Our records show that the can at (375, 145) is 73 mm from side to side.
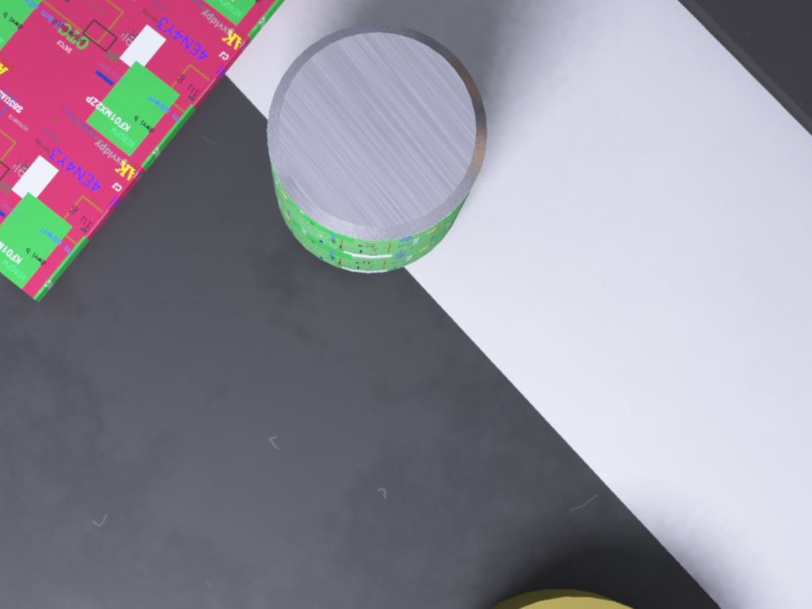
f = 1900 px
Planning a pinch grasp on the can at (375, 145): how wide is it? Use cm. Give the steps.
Real size ≈ 7.3 cm (as stated)
Answer: 7.3 cm
